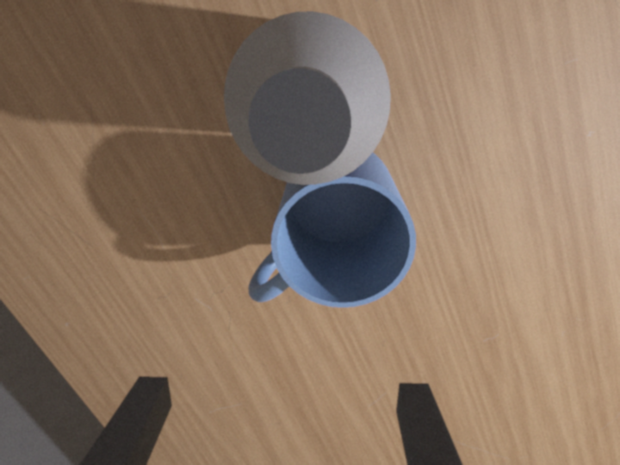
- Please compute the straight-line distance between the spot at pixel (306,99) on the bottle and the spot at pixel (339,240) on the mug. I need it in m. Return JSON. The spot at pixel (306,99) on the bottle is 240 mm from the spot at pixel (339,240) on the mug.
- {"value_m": 0.24}
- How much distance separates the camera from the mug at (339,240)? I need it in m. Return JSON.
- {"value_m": 0.391}
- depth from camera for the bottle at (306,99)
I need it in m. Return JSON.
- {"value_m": 0.16}
